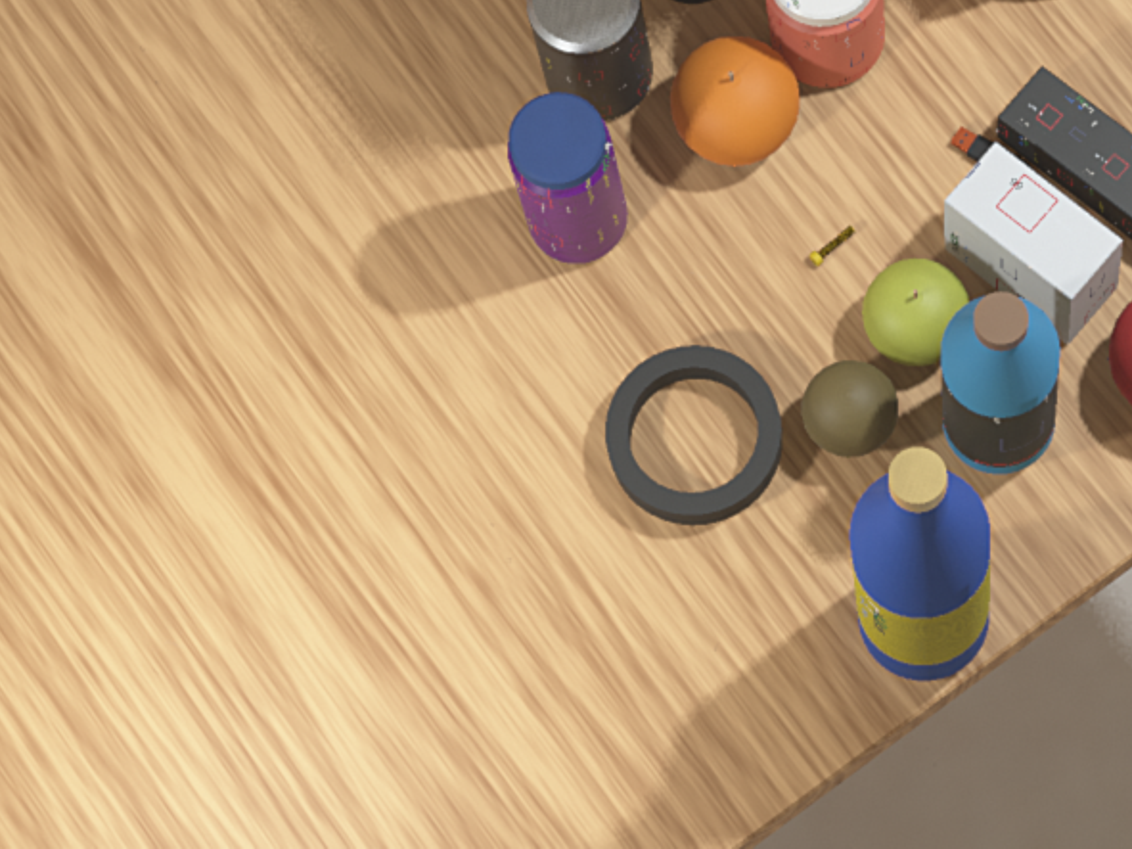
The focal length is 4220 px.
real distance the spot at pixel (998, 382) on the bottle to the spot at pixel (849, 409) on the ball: 0.13 m.
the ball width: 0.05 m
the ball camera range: 2.24 m.
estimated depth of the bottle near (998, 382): 2.15 m.
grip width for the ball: 0.05 m.
